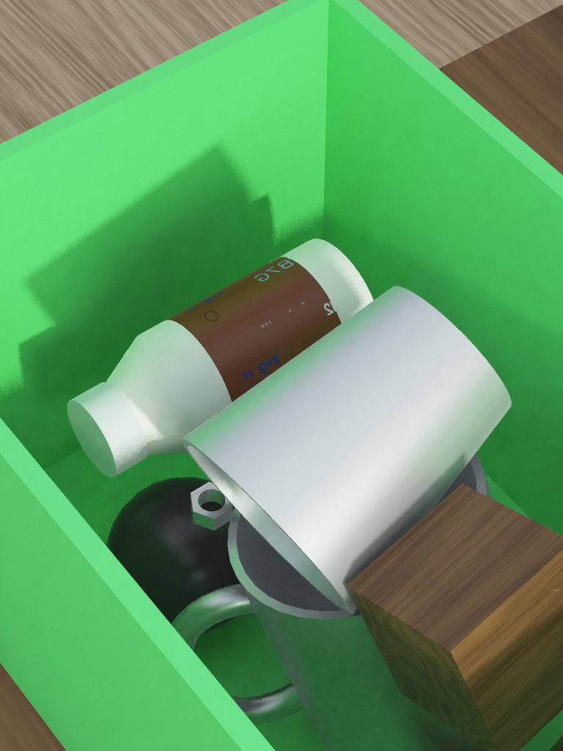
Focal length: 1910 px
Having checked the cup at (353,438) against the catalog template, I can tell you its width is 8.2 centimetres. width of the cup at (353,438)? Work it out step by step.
Real size ≈ 8.2 cm (as stated)
No estimate is needed, so the answer is 8.2 cm.
